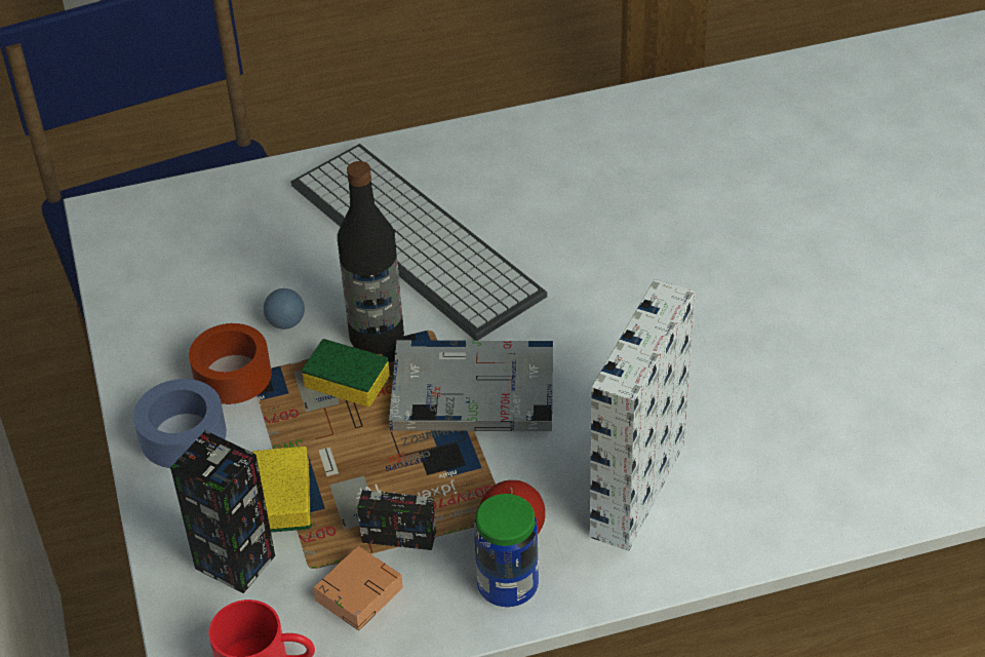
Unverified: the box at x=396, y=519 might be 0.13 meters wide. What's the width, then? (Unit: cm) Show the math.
Depth ≈ 221.9 cm
Edge pixels: (358, 516), (434, 524)
Size in the image = sqrt((434 - 358)^2 + (524 - 516)^2) = 76 px
Focal length ≈ 1820 px
Real size = depth * size in the image / focal length = 221.9 * 76 / 1820 = 9.3 cm
